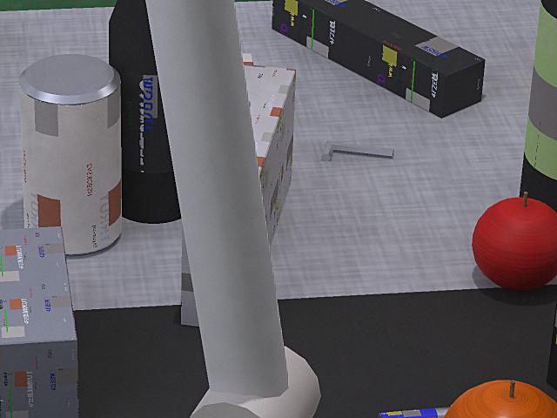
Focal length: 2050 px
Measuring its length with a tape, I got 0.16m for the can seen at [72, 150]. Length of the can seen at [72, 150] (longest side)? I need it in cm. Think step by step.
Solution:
Actual size ≈ 16.0 cm (your figure)
No estimate is needed, so the answer is 16.0 cm.
